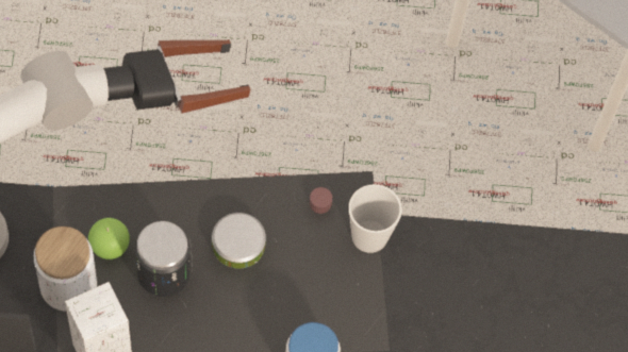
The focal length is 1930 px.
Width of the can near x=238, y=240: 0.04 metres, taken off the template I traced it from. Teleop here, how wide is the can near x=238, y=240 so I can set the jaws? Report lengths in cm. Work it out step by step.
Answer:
Actual span ≈ 4.0 cm (from the question)
So the width is 4.0 cm.
